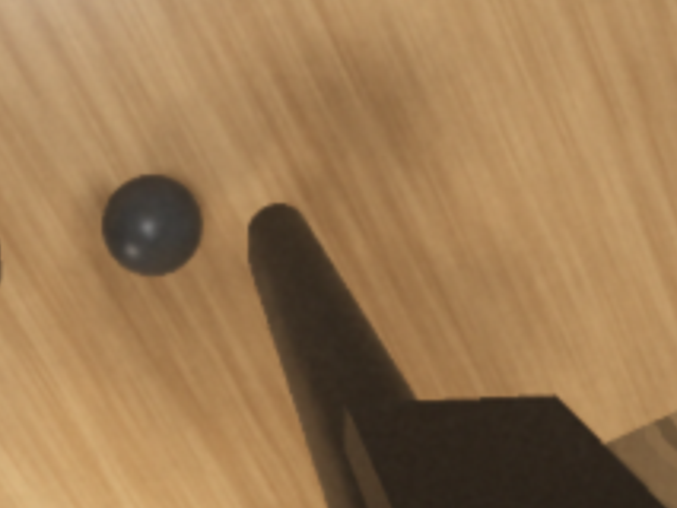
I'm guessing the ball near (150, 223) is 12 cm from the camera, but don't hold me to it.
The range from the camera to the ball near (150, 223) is 23.9 cm.
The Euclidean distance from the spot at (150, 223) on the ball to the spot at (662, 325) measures 23.9 cm.
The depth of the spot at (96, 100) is 25.2 cm.
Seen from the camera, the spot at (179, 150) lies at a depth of 27 cm.
